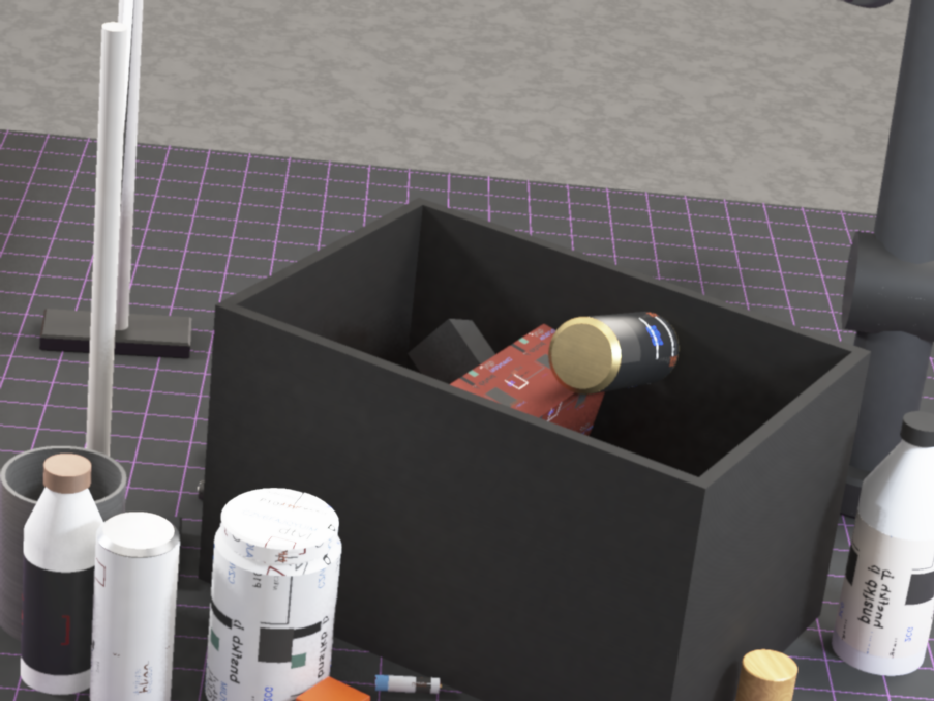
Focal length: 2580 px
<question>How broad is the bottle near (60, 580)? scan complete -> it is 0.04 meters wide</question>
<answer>0.04 meters</answer>
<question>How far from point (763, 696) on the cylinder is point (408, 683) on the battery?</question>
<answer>0.21 meters</answer>
